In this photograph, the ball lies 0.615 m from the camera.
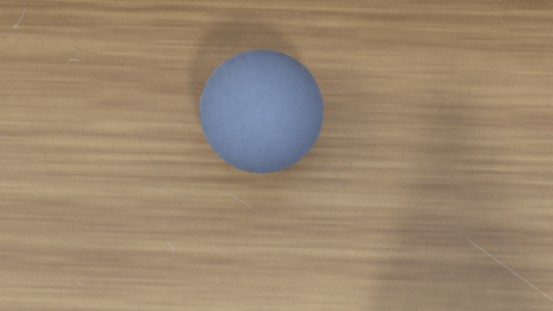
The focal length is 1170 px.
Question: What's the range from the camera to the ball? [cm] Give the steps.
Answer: Distance = 61.5 cm (from the question)
Answer: 61.5 cm
